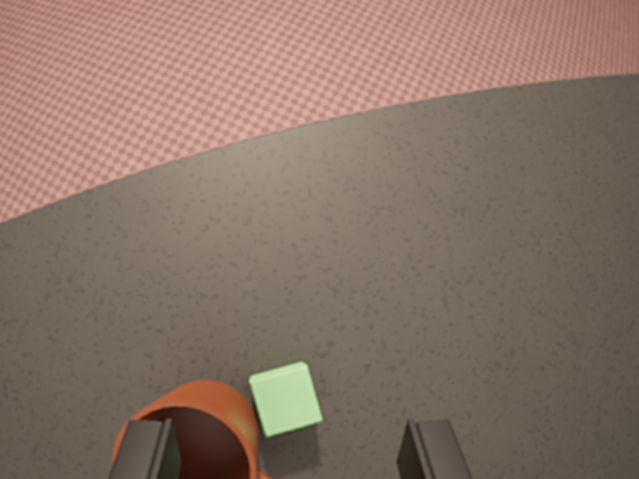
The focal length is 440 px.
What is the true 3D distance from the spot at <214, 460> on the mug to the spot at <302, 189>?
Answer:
224 millimetres
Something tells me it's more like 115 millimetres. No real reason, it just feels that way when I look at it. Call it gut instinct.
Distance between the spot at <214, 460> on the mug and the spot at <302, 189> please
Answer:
224 millimetres
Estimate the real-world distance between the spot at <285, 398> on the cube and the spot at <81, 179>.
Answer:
1256 millimetres
